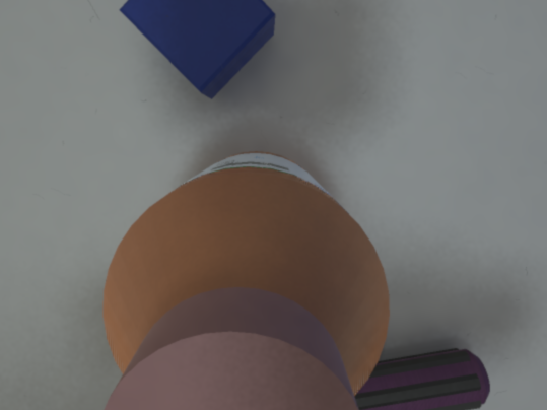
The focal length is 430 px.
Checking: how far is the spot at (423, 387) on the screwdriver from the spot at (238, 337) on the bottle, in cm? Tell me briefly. About 13.8 centimetres apart.
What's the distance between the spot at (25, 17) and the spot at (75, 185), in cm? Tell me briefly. My estimate is 6.1 centimetres.
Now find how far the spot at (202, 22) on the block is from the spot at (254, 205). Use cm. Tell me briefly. 7.8 centimetres or so.
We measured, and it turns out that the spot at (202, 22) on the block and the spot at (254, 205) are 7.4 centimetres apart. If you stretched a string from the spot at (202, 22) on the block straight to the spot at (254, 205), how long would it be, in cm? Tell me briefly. Straight line: 7.4 centimetres.
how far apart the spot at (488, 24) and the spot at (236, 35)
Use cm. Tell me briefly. 8.9 centimetres
